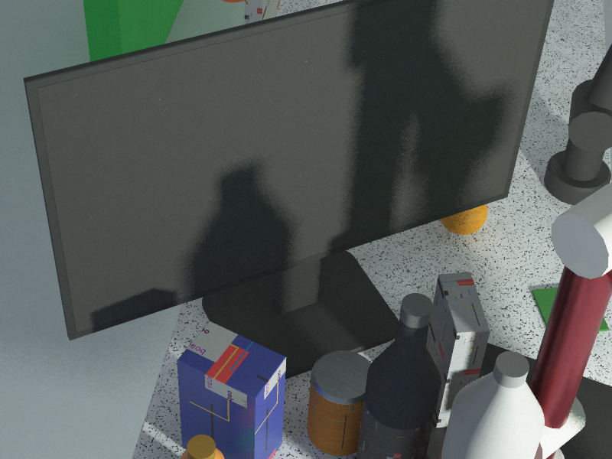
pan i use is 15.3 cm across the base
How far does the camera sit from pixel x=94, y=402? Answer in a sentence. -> It's about 234.8 cm away.
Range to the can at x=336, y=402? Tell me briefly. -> Somewhere near 120.8 cm.
